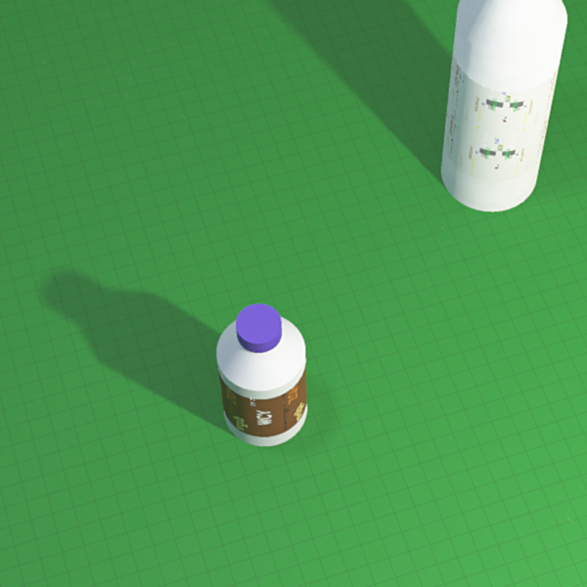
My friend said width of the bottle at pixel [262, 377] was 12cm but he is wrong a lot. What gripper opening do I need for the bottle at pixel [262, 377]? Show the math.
Depth ~ 105.8 cm
Edge pixels: (220, 377), (305, 372)
Size in pixels = sqrt((305 - 220)**2 + (377 - 372)**2) = 85 px
Focal length ~ 1580 px
Physical size = depth * size in pixels / focal length = 105.8 * 85 / 1580 = 5.7 cm
